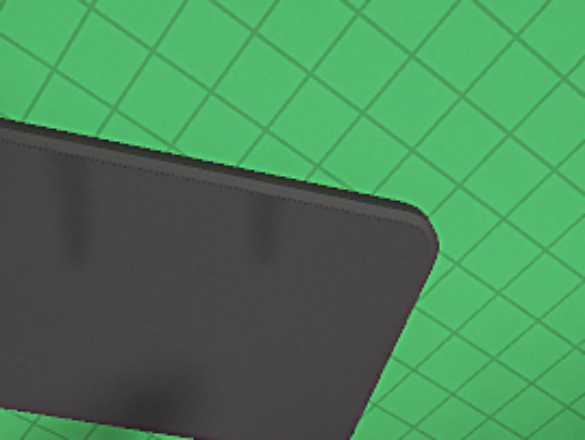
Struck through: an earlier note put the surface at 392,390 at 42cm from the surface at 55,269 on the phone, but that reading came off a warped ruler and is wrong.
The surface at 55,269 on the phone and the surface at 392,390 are 9cm apart.
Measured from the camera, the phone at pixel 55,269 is 16cm away.
